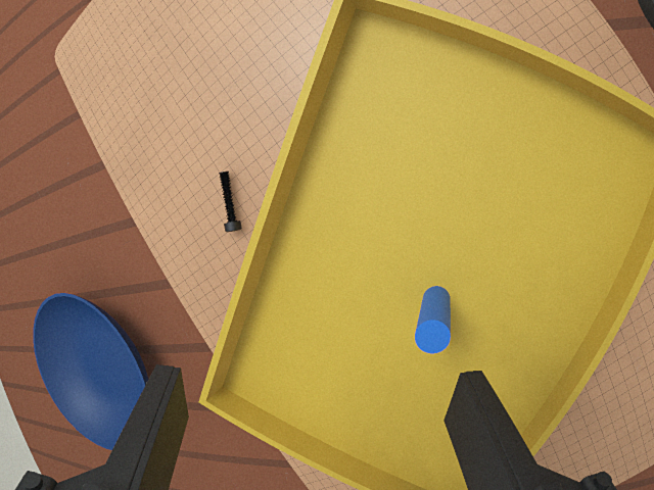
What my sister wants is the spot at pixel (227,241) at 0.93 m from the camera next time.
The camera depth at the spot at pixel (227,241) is 0.299 m.
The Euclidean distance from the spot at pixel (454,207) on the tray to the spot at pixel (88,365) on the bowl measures 0.38 m.
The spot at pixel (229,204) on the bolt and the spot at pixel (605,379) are 0.297 m apart.
